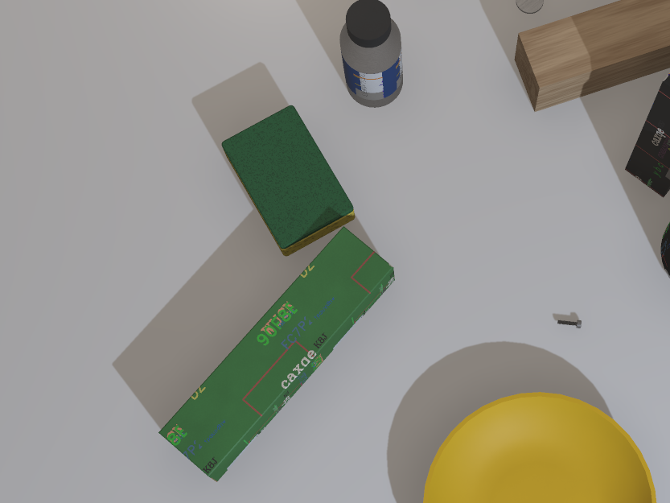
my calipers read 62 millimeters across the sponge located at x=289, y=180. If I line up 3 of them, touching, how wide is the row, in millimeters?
186 millimeters.
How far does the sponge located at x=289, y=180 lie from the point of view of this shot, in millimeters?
1013 millimeters.
